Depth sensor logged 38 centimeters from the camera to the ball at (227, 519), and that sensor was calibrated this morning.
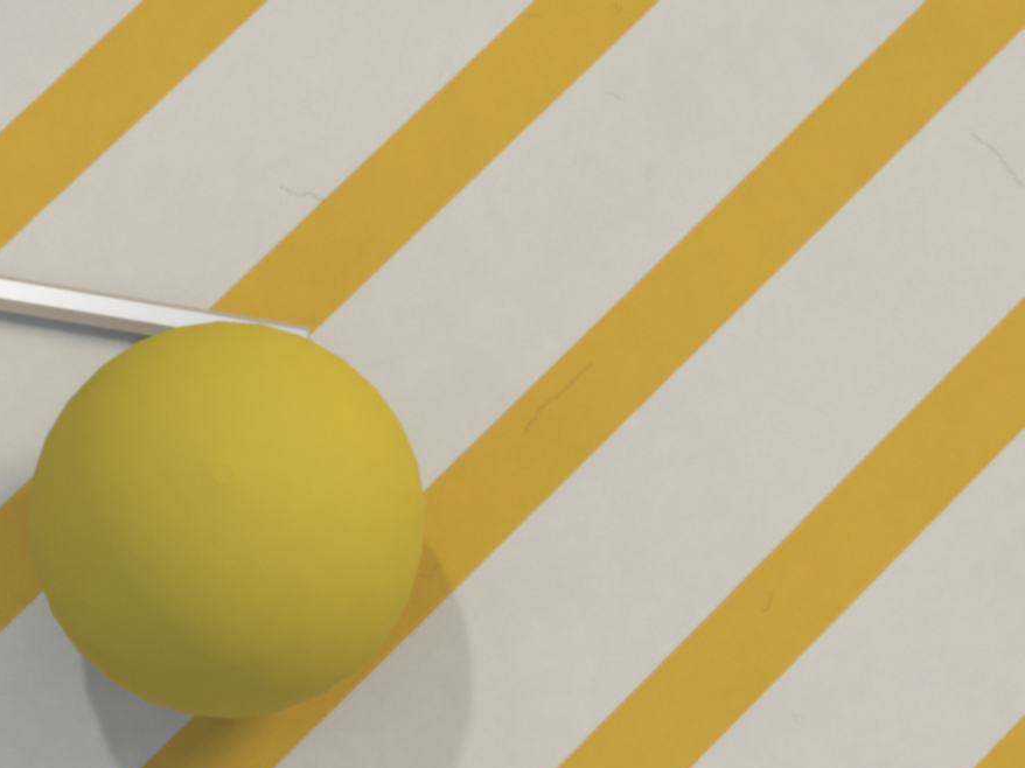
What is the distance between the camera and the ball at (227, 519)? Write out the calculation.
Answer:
Depth = 38.0 cm, as given
There's nothing to calculate: the depth is 38.0 cm.
